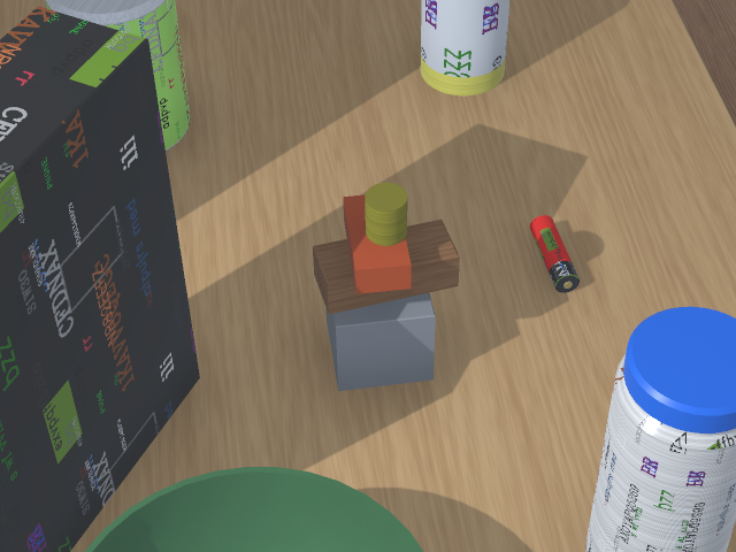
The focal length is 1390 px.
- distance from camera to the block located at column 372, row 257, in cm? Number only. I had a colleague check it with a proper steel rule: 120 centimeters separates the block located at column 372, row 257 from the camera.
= 120
